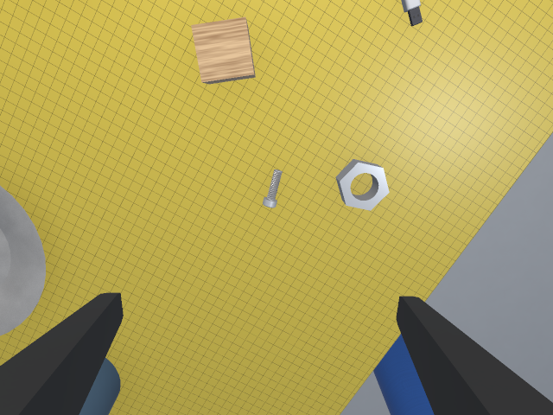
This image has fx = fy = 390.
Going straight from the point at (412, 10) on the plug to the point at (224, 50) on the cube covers 15.3 centimeters.
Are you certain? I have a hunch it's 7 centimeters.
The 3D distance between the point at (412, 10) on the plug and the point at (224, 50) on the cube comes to 15.3 centimeters.
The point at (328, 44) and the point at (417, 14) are 7.2 centimeters apart.
